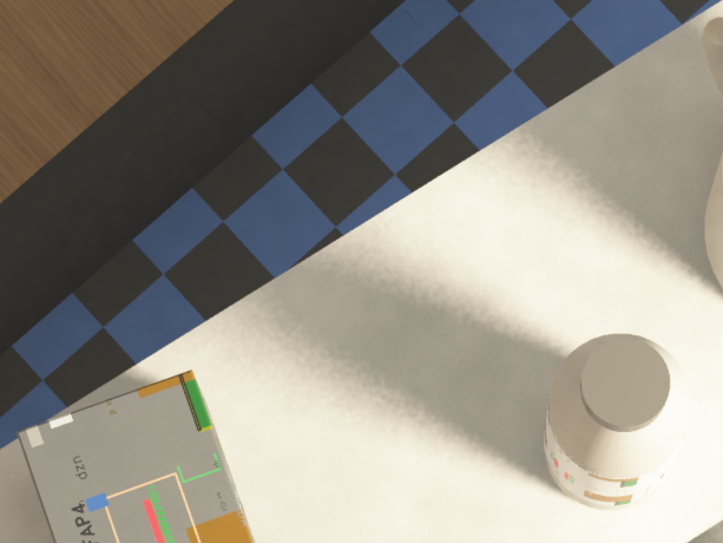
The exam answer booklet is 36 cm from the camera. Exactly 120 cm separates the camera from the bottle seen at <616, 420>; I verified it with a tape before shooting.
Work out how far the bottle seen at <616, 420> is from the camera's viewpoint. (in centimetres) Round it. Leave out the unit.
120
